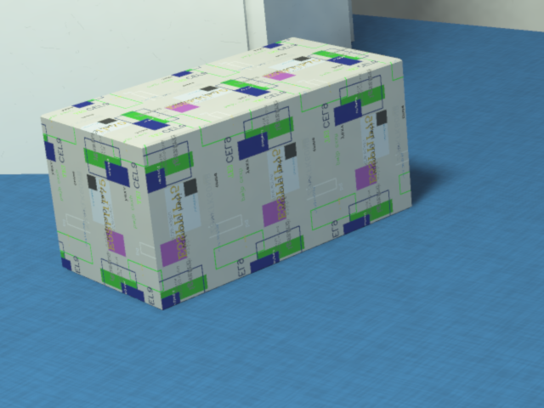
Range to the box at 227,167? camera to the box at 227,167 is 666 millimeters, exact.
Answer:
666 millimeters
